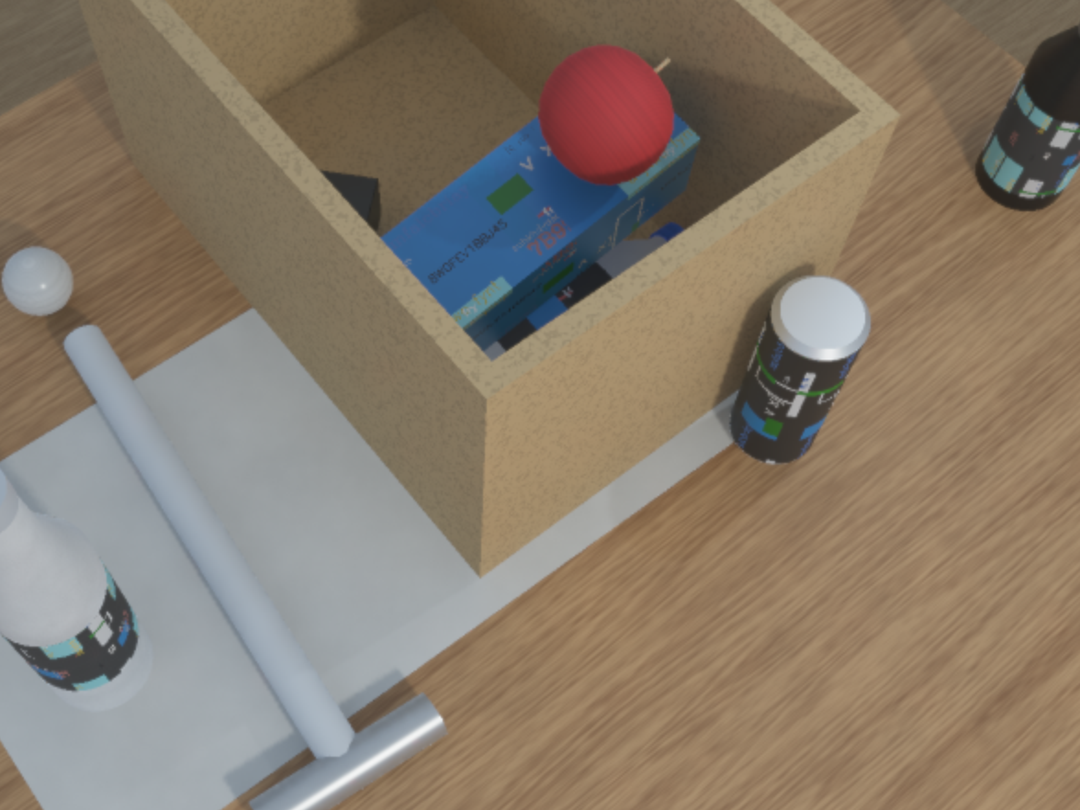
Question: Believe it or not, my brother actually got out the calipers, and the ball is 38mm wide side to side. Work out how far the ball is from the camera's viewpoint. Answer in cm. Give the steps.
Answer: Actual size ≈ 3.8 cm (given)
Edge pixels: (13, 256), (62, 306)
Size in the image = √((62 − 13)² + (306 − 256)²) = 70 px
Focal length ≈ 1380 px
Distance = focal length × actual size ÷ size in the image = 1380 × 3.8 ÷ 70 = 74.9 cm
